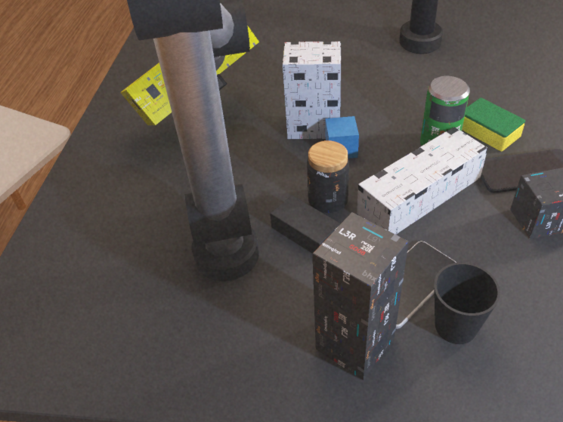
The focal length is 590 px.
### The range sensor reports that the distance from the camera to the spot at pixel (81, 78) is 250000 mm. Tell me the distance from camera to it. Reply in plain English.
That 250000 mm doesn't fit this picture. I'd estimate 2636 mm.

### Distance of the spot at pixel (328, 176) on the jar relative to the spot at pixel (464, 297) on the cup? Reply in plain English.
approx 254 mm

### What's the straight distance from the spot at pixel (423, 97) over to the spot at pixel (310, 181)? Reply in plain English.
About 361 mm.

